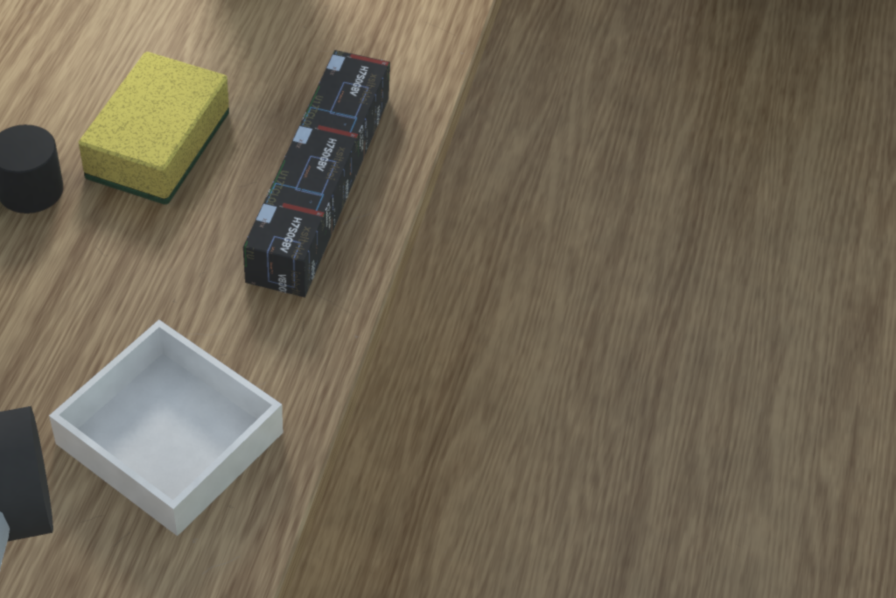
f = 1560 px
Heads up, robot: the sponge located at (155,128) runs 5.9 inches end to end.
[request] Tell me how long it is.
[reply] It's 5.9 inches long.
